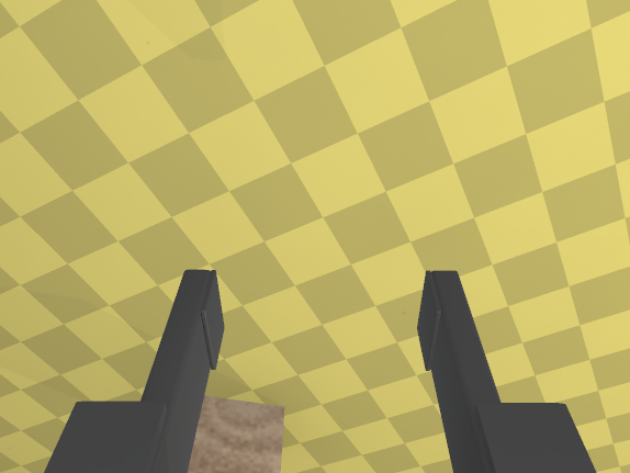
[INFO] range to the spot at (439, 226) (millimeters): 175
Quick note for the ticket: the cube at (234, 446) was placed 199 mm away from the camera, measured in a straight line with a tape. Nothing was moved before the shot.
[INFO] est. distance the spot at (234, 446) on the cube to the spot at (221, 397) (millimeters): 22
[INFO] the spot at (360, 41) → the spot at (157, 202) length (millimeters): 77
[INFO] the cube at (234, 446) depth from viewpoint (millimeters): 199
